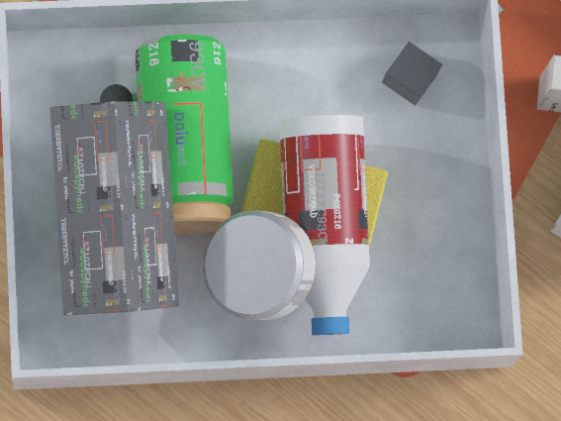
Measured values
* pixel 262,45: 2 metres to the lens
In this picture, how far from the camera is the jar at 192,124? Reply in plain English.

The distance from the camera to the jar at 192,124 is 1.93 metres.

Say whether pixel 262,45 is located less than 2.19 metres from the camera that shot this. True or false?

true

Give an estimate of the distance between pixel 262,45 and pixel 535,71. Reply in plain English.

The segment joining pixel 262,45 and pixel 535,71 has a length of 0.18 metres.

